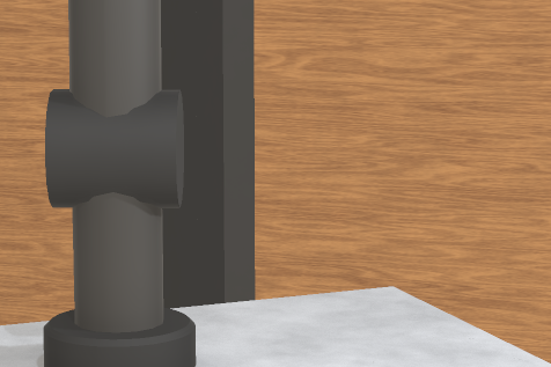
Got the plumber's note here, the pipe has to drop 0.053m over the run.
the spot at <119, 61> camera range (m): 1.33
